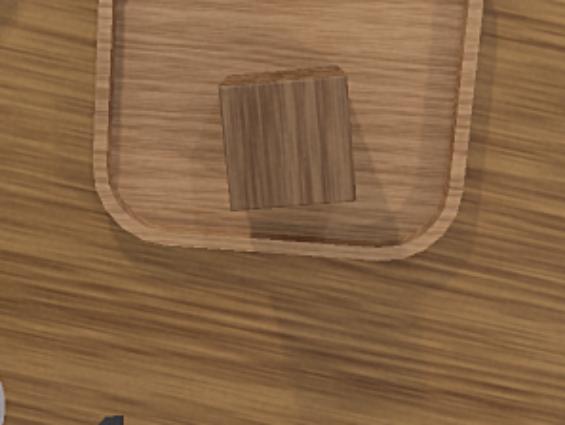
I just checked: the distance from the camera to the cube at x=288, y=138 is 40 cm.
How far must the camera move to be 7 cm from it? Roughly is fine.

33 cm

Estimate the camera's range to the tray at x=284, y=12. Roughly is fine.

about 45 cm

